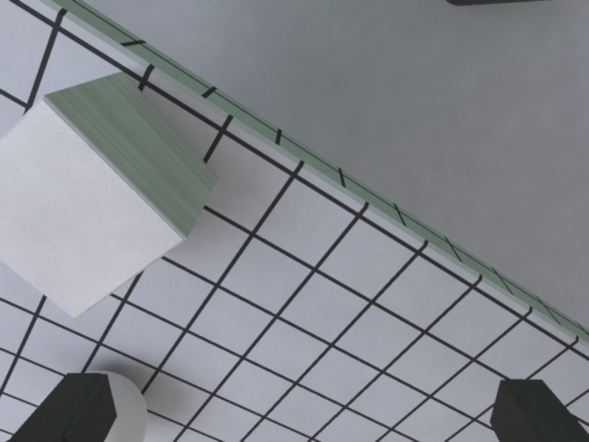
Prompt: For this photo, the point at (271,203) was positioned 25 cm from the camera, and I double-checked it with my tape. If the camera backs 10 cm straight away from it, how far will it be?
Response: 35 cm

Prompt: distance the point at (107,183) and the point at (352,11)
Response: about 103 cm

